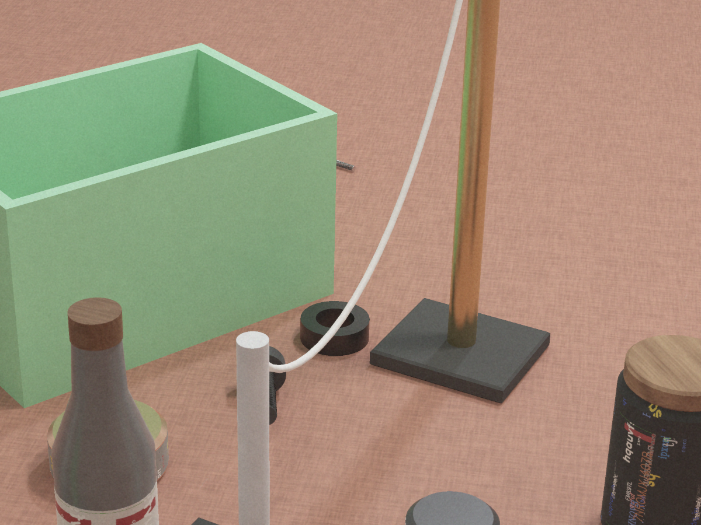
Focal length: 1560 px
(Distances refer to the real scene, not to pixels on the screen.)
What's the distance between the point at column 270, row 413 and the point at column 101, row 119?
13.9 in
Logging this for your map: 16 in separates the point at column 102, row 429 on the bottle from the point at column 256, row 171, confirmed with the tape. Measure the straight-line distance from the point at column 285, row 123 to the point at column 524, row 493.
14.2 in
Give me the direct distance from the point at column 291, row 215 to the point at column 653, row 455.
16.1 in
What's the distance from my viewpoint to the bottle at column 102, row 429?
34.7 in
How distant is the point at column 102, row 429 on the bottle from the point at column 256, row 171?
16 in
